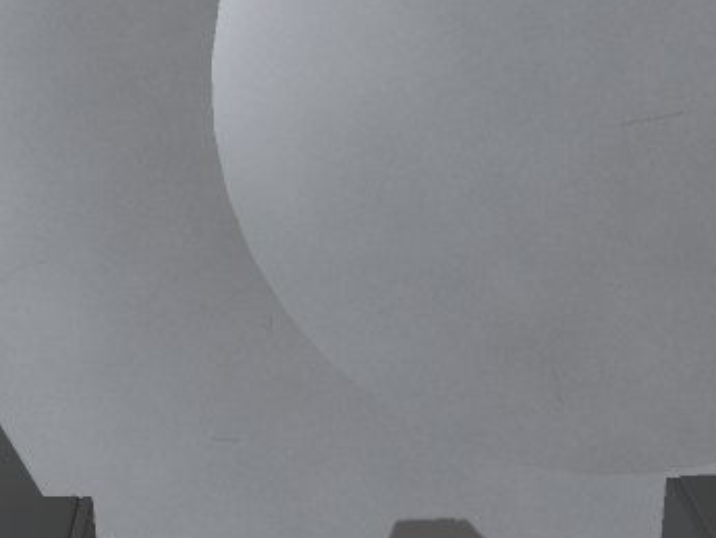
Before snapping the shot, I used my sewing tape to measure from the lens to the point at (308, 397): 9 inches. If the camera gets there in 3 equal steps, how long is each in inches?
3 inches.

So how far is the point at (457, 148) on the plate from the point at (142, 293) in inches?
Around 2.5 inches.

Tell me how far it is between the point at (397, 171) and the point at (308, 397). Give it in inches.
Around 1.7 inches.

